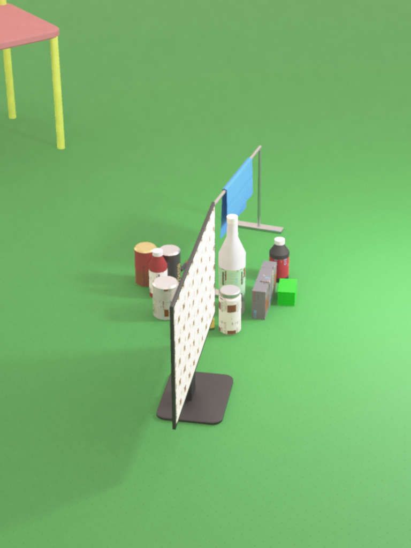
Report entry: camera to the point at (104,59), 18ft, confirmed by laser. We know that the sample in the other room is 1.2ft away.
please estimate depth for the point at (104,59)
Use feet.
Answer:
18ft
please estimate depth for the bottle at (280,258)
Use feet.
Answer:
12ft
